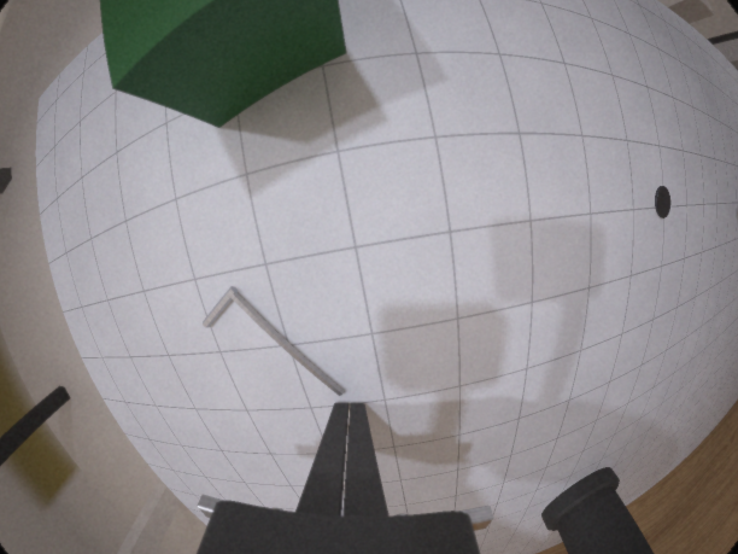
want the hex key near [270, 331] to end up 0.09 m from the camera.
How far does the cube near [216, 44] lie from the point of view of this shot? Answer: It's roughly 0.046 m from the lens.
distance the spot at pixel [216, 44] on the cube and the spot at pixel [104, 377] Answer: Estimated: 0.213 m.
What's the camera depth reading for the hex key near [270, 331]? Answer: Maybe 0.111 m.
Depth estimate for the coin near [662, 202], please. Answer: Around 0.094 m.
